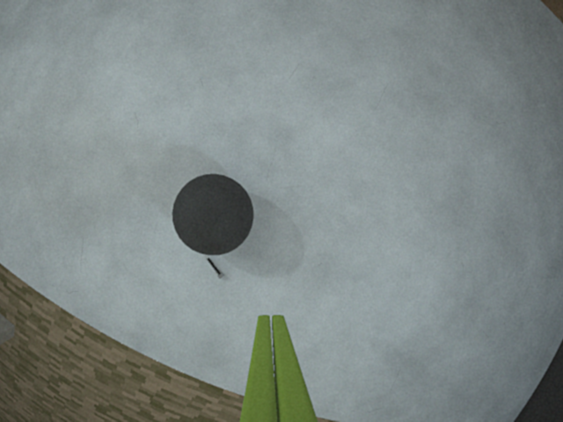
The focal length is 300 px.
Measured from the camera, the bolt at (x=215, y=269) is 23.2 cm away.
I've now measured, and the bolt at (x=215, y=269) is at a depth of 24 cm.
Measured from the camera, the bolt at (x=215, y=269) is 24 cm away.
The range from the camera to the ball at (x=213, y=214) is 18.3 cm.
